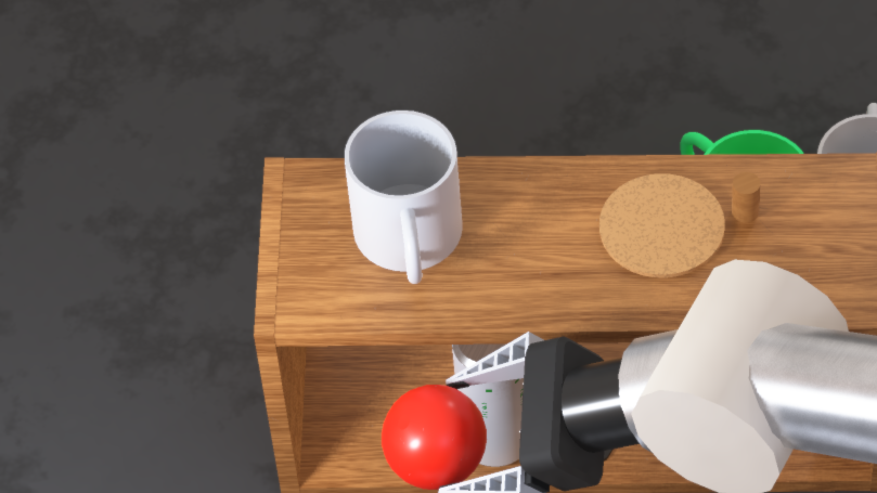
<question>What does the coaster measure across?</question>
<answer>Probably around 9 centimetres.</answer>
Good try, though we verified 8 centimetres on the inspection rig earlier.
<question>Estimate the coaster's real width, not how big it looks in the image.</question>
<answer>According to the information above, 8 centimetres.</answer>
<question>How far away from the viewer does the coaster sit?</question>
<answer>It's 215 centimetres away.</answer>
